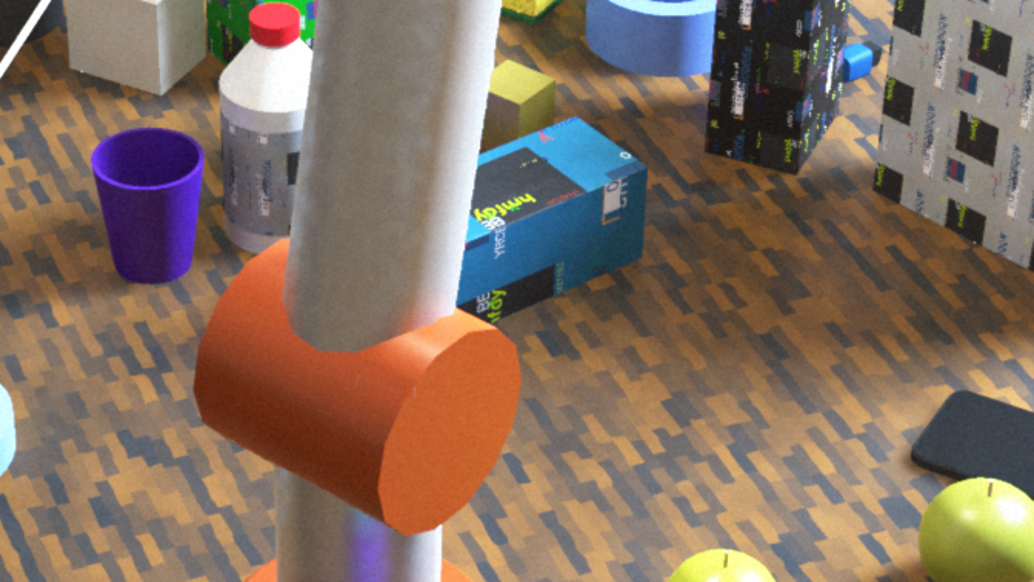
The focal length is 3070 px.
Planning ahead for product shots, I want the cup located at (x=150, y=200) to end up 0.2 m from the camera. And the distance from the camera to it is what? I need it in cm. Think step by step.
True span ≈ 5.8 cm
Edges: (100, 206), (197, 206)
Span in pixels = 197 - 100 = 97 px
Depth = focal length · true span / span in pixels = 3070 · 5.8 / 97 = 183.6 cm
